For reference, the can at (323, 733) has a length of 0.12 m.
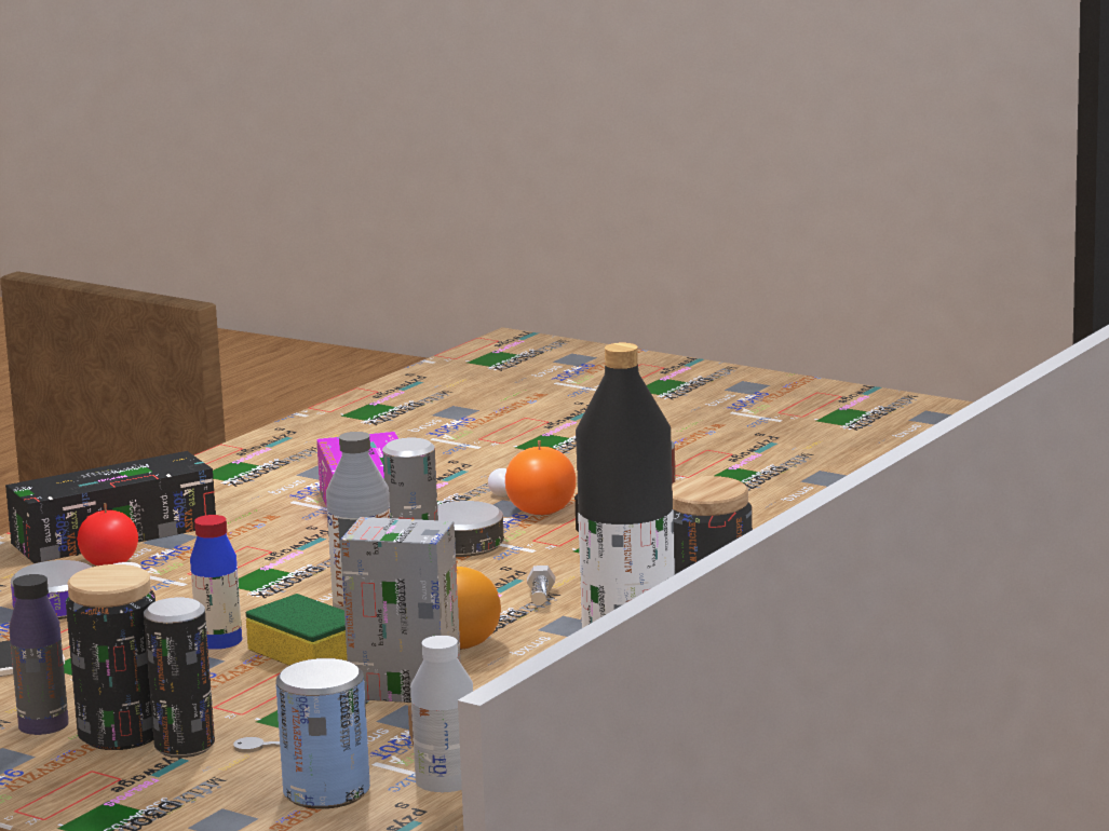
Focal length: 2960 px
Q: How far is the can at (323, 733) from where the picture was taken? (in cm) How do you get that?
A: Actual size ~ 12.0 cm, as given
Edge pixels: (318, 660), (328, 807)
Size in the image = sqrt((328 - 318)**2 + (807 - 660)**2) = 147 px
Depth = focal length * actual size / size in the image = 2960 * 12.0 / 147 = 241.6 cm
